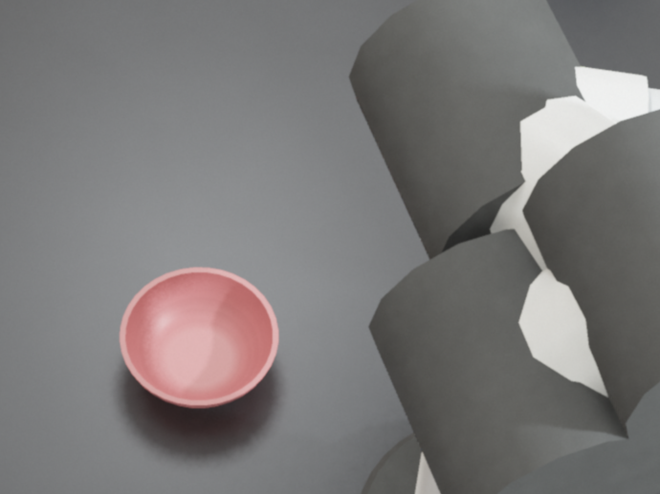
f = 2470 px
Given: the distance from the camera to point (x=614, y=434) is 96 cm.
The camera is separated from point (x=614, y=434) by 96 cm.
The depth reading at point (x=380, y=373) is 120.5 cm.
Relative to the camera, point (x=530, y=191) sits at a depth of 99.8 cm.
